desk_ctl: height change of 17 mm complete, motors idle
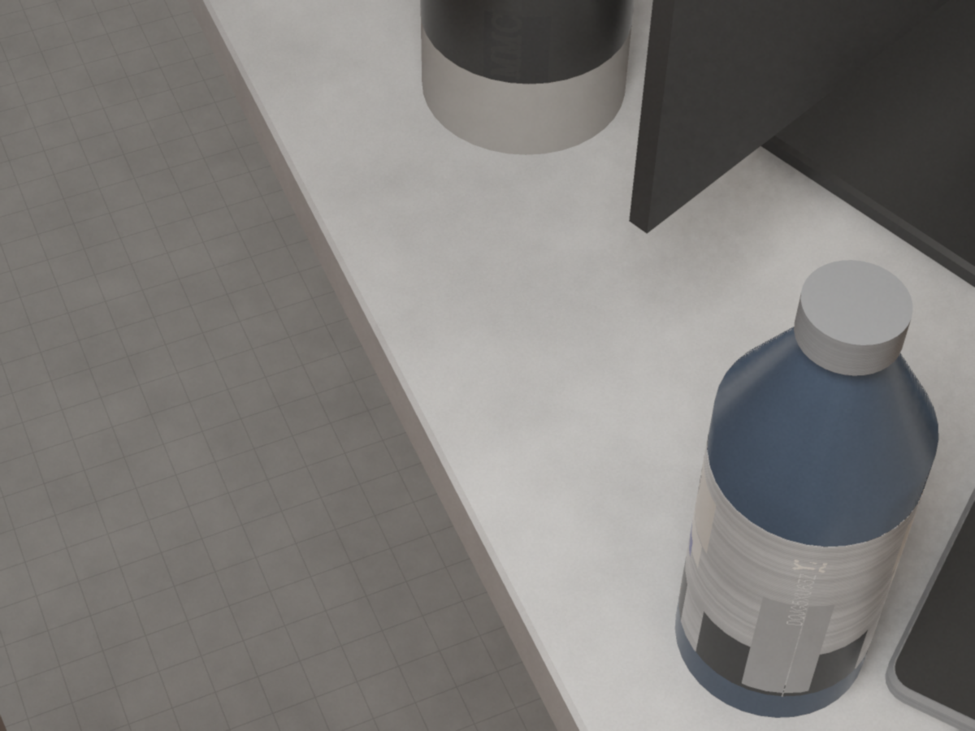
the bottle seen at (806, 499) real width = 63 mm
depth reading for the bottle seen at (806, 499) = 520 mm
